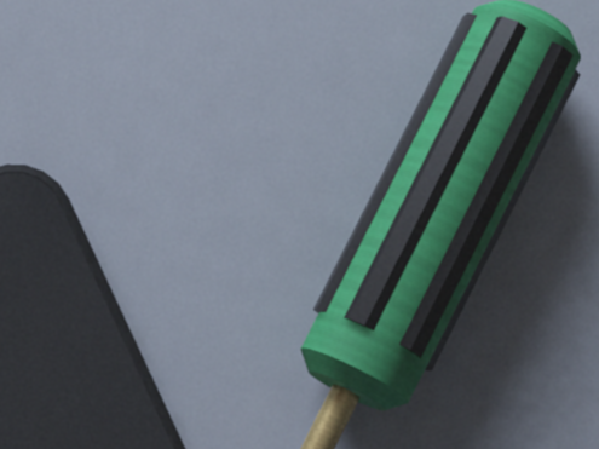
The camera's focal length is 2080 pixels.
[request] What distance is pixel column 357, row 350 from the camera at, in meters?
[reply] Pixel column 357, row 350 has a depth from the camera of 0.353 m.
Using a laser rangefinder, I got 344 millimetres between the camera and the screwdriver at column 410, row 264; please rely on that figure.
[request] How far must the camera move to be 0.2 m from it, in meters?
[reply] That would be 0.144 m.
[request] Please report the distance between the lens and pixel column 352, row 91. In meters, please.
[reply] Pixel column 352, row 91 sits 0.369 m from the camera.
